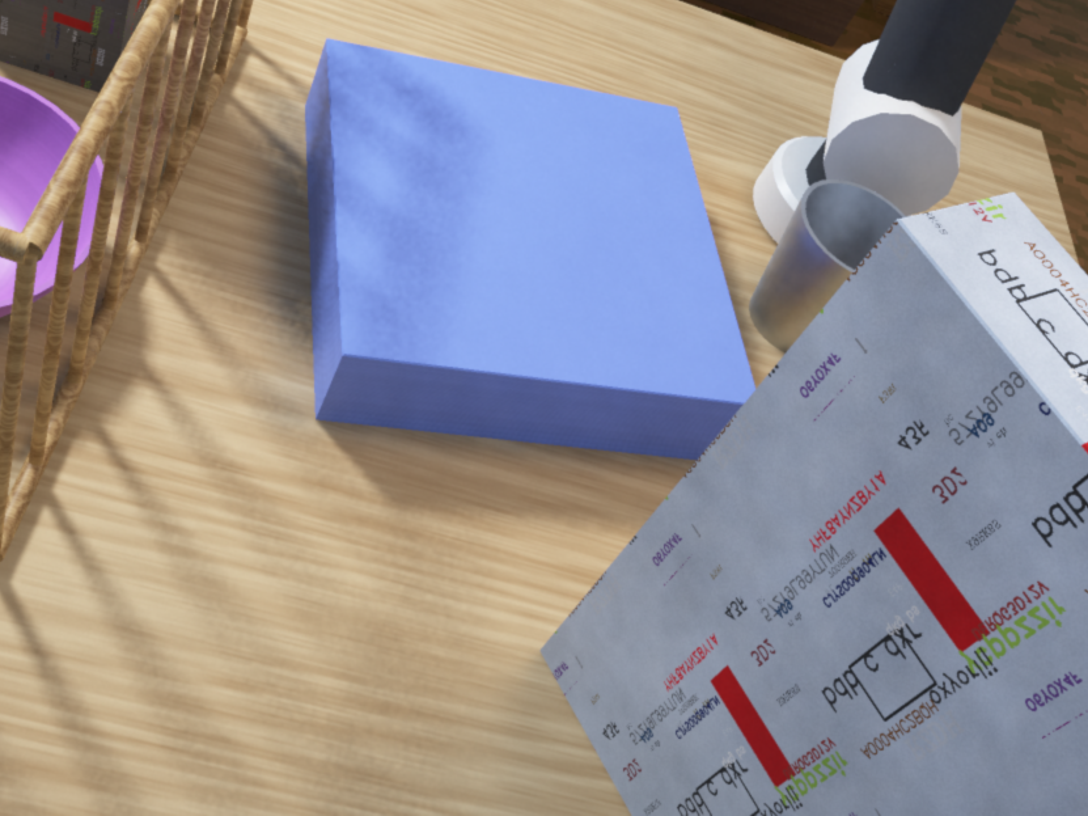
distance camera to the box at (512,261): 70 centimeters
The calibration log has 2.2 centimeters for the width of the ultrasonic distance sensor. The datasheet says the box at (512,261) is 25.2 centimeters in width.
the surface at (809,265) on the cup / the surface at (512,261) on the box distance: 19.5 centimeters
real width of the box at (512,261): 25.2 centimeters
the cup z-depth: 82.6 centimeters
